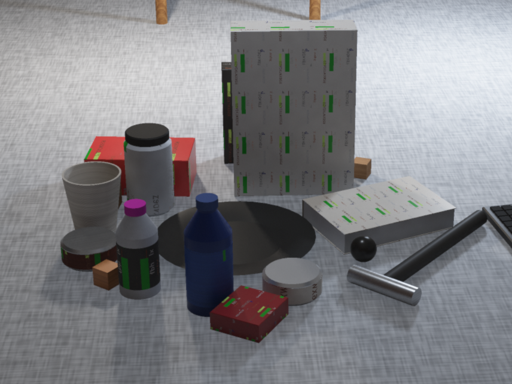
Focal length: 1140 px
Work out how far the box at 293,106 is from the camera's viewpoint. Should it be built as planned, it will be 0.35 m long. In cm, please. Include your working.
True size ~ 29.4 cm
Edge pixels: (293, 20), (295, 194)
Apparent size = sqrt((295 - 293)**2 + (194 - 20)**2) = 174 px
Distance = focal length * true size / apparent size = 1140 * 29.4 / 174 = 192.6 cm
